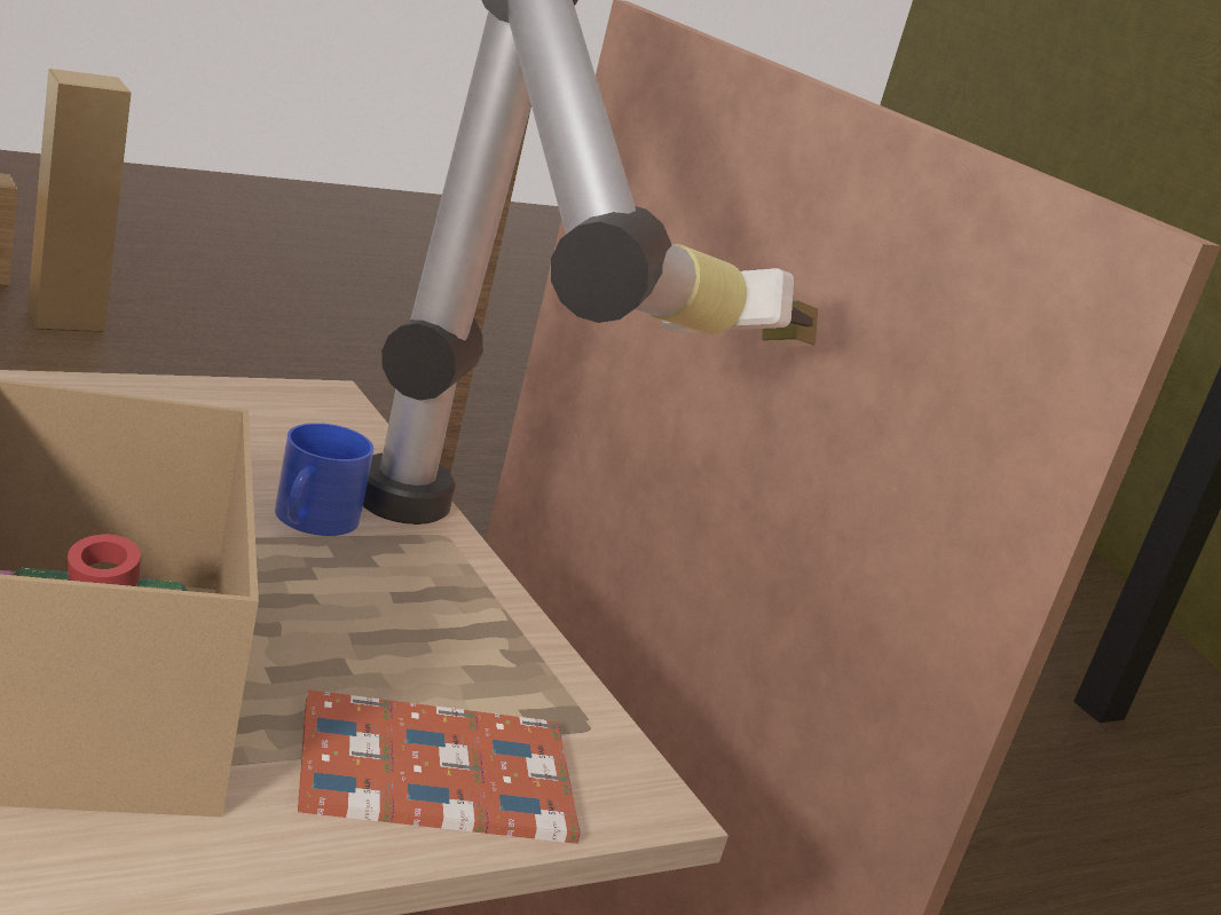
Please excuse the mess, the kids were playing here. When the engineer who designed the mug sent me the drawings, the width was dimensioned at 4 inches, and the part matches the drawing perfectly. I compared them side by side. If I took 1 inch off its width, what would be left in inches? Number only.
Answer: 3
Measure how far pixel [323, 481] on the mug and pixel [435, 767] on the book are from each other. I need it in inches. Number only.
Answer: 18.5
